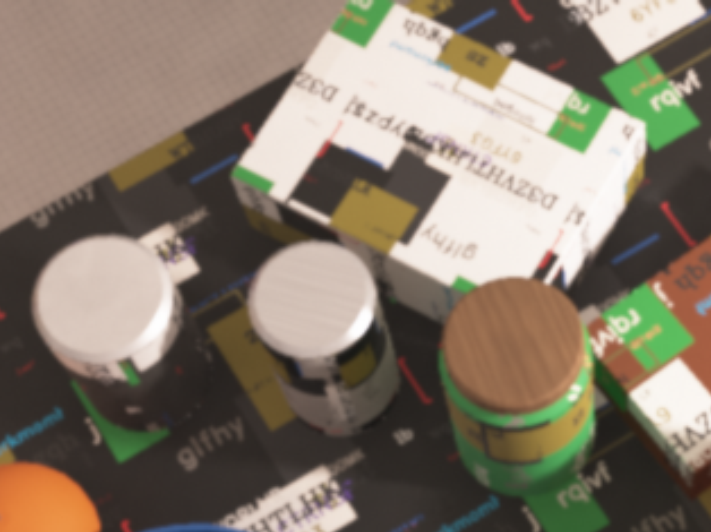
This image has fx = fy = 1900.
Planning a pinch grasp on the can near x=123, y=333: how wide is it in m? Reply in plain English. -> The width across the can near x=123, y=333 works out to 0.07 m.
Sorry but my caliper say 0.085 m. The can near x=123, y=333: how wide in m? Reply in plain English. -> The true width of the can near x=123, y=333 is 0.085 m.
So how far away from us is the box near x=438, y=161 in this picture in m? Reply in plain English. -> The distance between the lens and the box near x=438, y=161 is 1.292 m.
